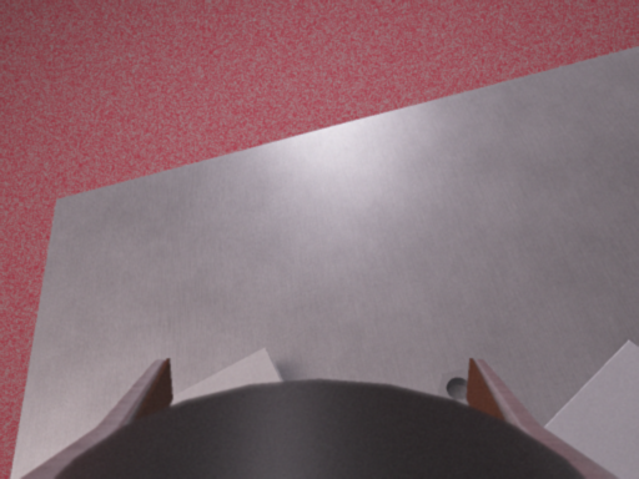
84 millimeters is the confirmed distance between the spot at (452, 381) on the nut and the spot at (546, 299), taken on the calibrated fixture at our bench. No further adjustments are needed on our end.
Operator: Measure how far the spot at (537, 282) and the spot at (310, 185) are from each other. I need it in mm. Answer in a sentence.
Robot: As the crow flies, the spot at (537, 282) to the spot at (310, 185) is 189 millimeters.
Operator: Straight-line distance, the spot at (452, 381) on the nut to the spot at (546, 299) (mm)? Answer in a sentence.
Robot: As the crow flies, the spot at (452, 381) on the nut to the spot at (546, 299) is 84 millimeters.
